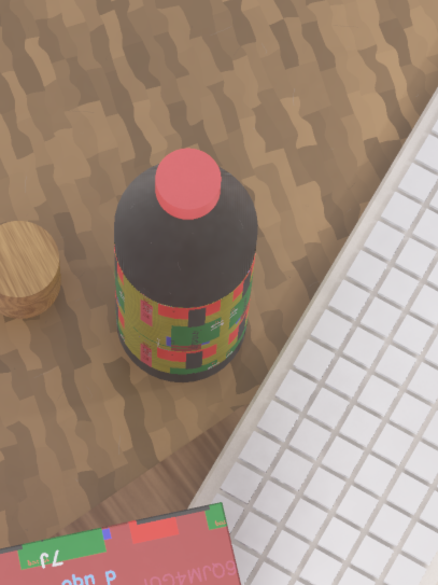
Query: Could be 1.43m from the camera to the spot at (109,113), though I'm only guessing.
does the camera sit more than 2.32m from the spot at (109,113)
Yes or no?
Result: No.
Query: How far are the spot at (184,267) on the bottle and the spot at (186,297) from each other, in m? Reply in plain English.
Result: About 0.02m apart.
